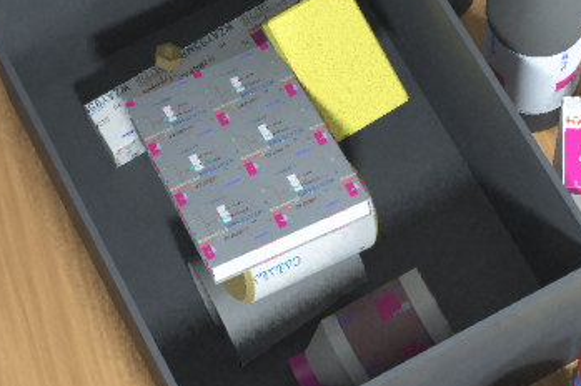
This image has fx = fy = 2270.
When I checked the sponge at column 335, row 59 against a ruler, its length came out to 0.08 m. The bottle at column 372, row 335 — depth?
Relative to the camera, the bottle at column 372, row 335 sits at a depth of 1.29 m.
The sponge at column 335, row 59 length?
The true length of the sponge at column 335, row 59, not its pixel size, is 0.08 m.
